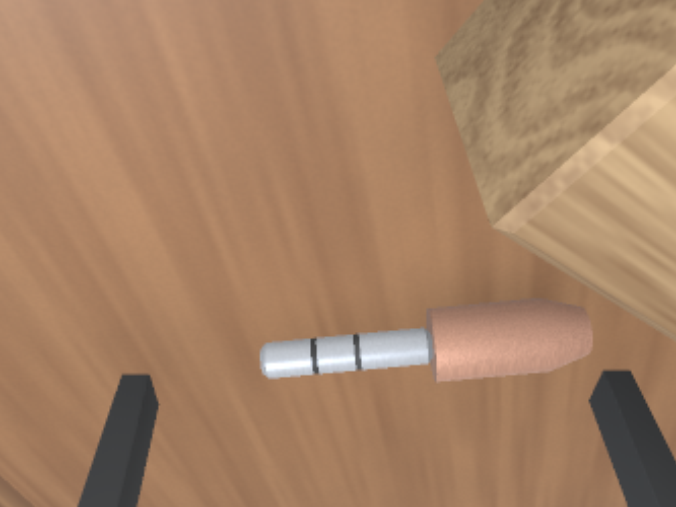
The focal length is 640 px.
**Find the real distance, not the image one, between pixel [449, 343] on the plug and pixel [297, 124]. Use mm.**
44 millimetres

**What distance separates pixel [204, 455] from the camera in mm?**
146 millimetres

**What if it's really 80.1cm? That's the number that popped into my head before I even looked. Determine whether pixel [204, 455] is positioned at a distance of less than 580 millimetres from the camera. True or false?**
true

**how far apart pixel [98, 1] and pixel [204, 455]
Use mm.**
103 millimetres

